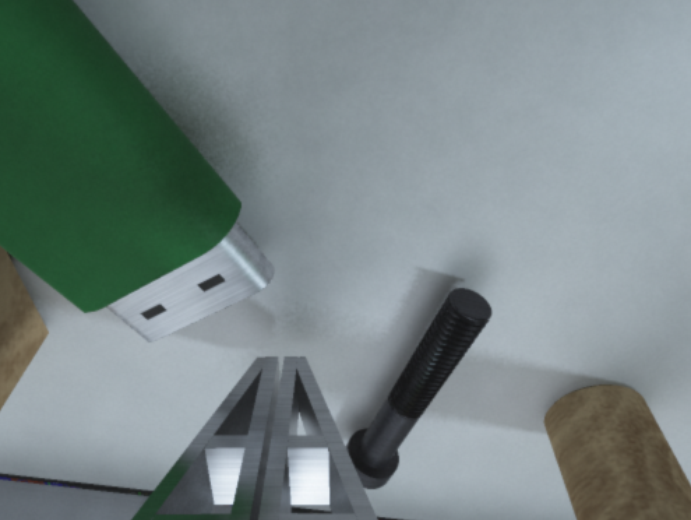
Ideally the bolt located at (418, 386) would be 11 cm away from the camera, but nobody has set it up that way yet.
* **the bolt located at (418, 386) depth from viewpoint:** 9.4 cm
